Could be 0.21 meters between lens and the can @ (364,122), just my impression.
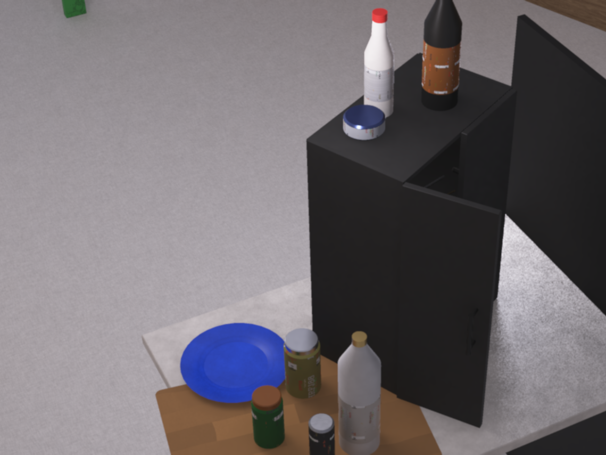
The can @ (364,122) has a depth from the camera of 2.52 meters.
